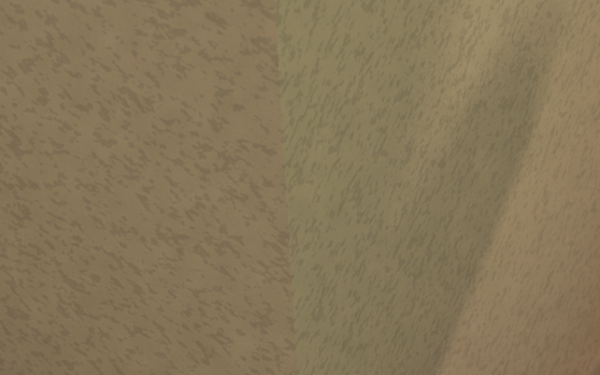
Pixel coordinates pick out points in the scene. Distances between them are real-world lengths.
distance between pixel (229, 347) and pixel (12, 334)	40 mm.
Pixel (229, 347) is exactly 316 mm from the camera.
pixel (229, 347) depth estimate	316 mm.
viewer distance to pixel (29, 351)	345 mm.
